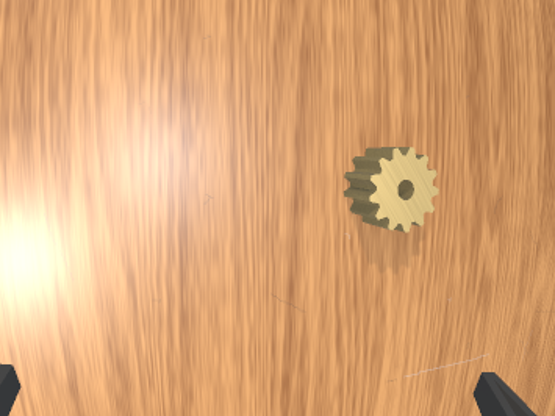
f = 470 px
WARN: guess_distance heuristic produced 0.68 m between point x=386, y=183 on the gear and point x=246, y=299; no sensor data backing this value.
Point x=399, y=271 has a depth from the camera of 0.189 m.
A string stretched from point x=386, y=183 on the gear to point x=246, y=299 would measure 0.064 m.
